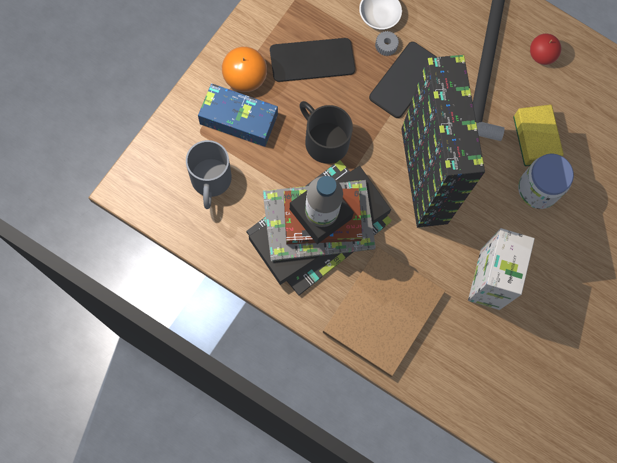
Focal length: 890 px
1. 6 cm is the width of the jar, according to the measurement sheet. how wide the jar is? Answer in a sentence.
The width across the jar works out to 6 cm.
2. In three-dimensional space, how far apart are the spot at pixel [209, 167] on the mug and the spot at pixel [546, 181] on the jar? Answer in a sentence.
Between the spot at pixel [209, 167] on the mug and the spot at pixel [546, 181] on the jar, the distance is 46 cm.
